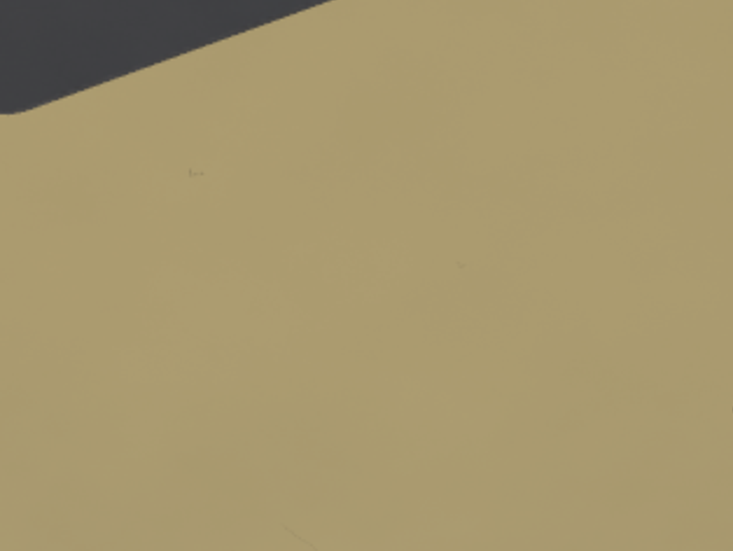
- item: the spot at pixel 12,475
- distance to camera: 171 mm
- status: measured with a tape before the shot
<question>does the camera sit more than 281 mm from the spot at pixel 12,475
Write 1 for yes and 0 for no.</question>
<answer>0</answer>
